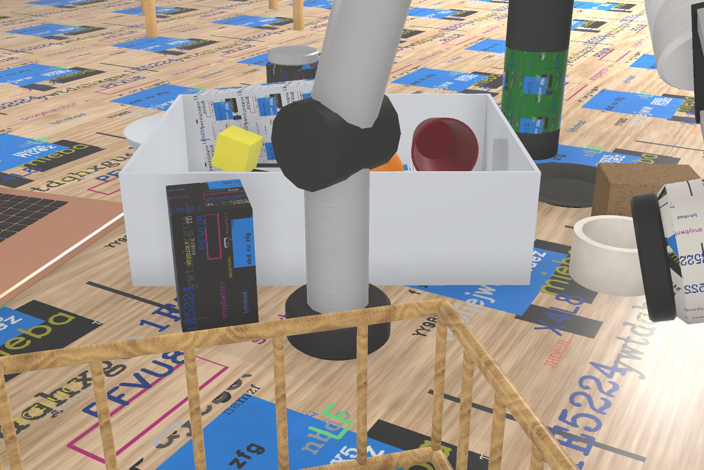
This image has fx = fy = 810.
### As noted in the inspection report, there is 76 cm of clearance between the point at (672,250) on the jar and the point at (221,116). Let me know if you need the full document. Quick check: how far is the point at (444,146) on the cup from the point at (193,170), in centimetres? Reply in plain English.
Straight line: 40.1 cm.

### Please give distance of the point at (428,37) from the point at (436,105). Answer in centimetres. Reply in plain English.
It comes to 127.2 cm.

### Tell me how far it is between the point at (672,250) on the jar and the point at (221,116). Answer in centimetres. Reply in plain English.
It's 76 cm, as stated.

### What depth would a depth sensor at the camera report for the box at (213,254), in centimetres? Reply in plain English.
That's 82.9 cm.

